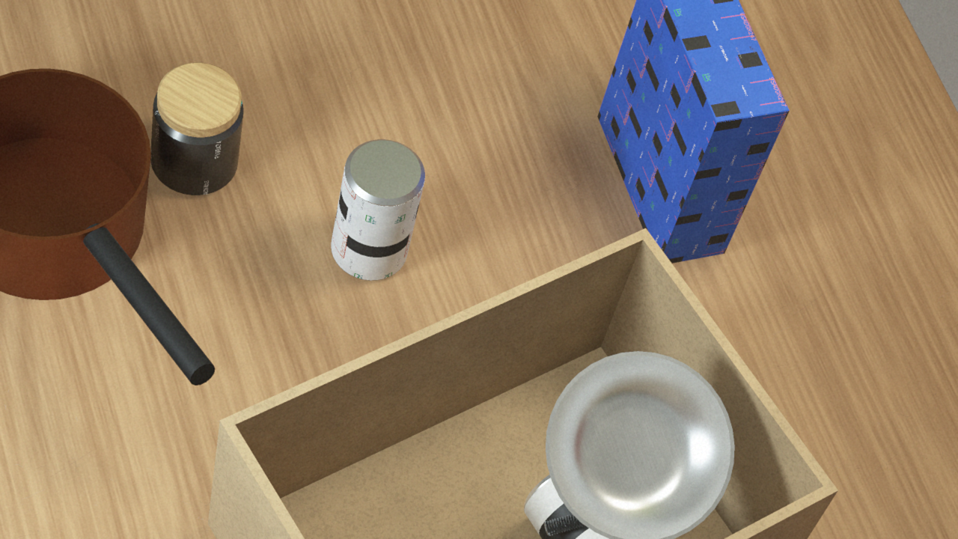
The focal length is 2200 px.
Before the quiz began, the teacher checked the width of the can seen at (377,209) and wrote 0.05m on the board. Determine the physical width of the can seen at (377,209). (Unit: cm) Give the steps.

True size ≈ 5.0 cm (from the question)
Answer: 5.0 cm
